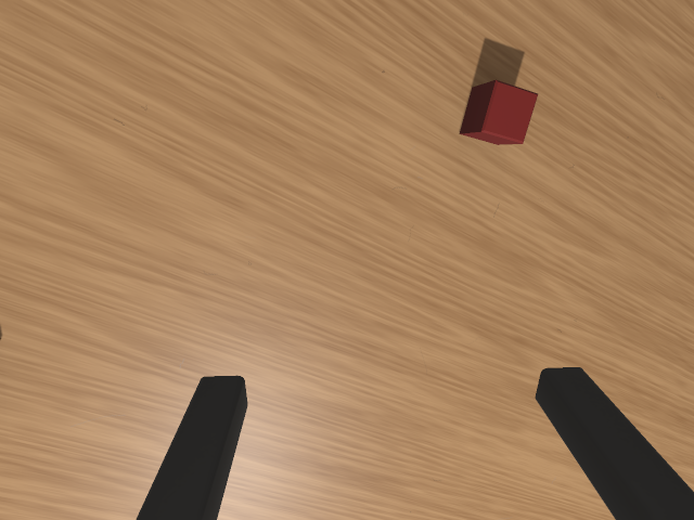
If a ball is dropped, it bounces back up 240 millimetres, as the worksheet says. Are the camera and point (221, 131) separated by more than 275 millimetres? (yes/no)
No.

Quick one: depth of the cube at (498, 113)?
223 millimetres.

